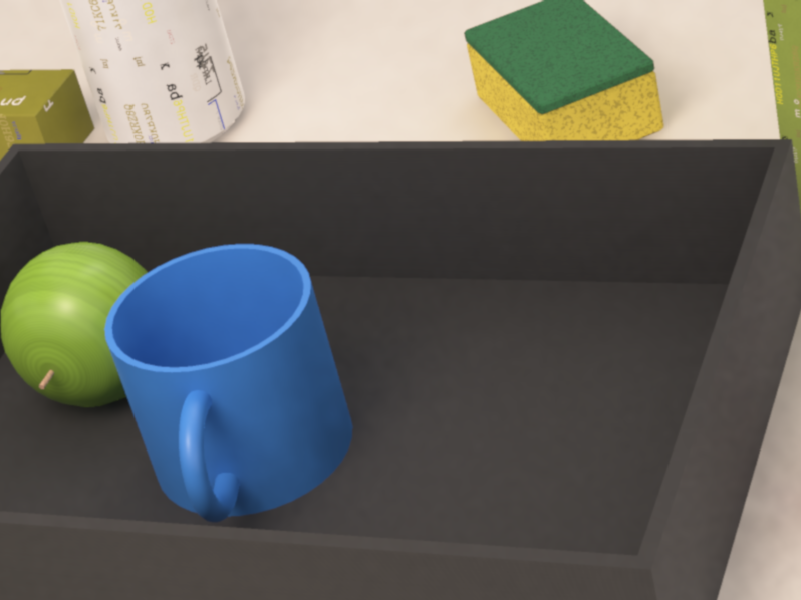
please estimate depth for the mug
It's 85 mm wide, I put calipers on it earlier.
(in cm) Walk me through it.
Actual size = 8.5 cm (from the question)
Endpoints: (134, 415), (328, 345)
Apparent size = sqrt((328 - 134)**2 + (415 - 345)**2) = 206 px
Focal length ~ 2110 px
Depth = focal length * actual size / apparent size = 2110 * 8.5 / 206 = 87.1 cm
